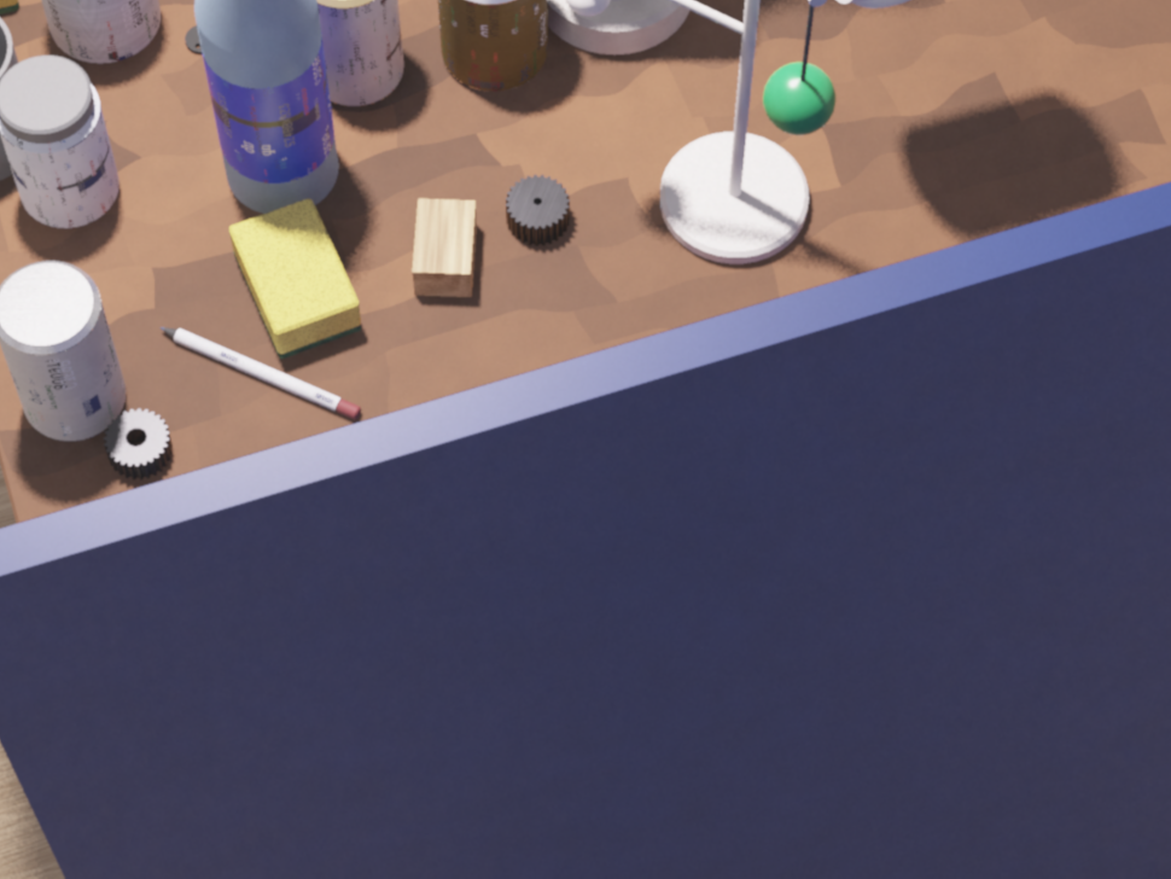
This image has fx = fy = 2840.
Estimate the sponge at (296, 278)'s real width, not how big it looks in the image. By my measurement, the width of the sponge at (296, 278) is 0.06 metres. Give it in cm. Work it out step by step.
Actual span ≈ 6.0 cm (your figure)
There's nothing to calculate: the width is 6.0 cm.
